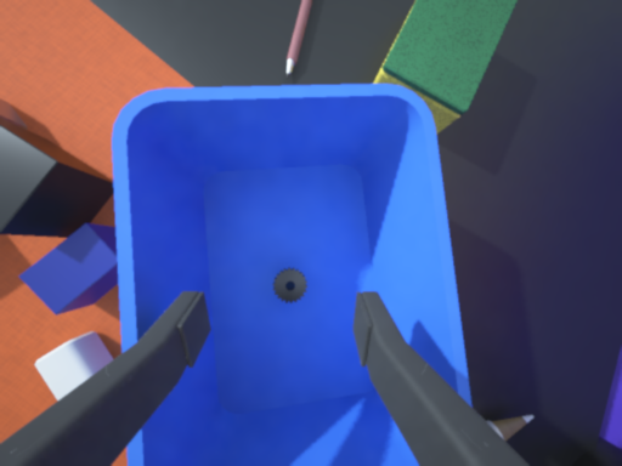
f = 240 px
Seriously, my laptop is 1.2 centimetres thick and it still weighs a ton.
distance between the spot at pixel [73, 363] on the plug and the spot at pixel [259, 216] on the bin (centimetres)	14
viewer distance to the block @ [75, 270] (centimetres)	14
